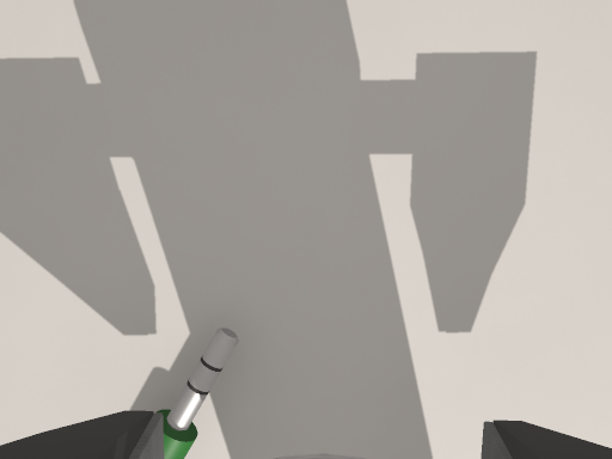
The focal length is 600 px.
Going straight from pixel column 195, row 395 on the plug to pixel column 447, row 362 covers 7 cm.
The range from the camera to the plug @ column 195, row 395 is 15 cm.
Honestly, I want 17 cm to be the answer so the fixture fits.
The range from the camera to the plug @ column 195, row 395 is 15 cm.
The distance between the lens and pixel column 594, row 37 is 15 cm.
